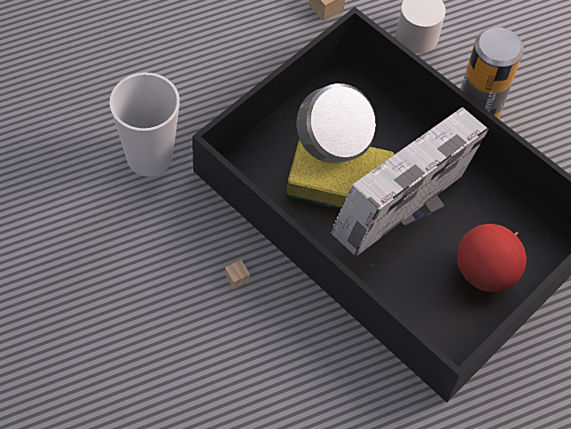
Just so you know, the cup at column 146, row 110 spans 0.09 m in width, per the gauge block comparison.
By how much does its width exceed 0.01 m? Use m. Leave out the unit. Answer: 0.08
